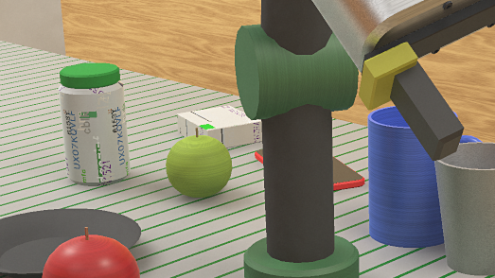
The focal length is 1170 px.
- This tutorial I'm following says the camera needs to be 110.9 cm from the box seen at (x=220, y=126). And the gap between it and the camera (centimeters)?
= 140.5
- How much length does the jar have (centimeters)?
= 13.3
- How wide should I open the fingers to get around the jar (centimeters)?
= 6.9
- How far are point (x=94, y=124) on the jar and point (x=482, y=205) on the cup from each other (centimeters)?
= 47
